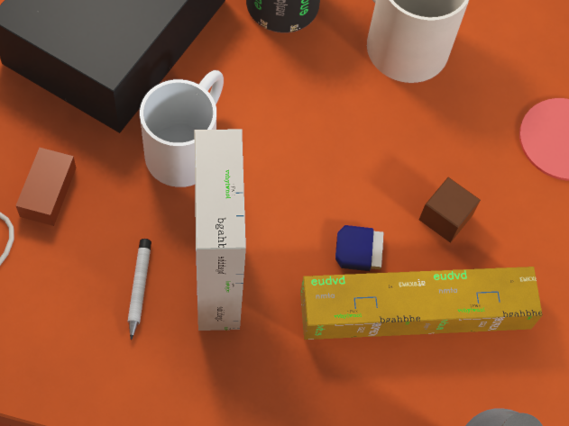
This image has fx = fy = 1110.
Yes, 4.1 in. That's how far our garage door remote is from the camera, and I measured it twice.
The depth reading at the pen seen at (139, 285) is 38.2 in.
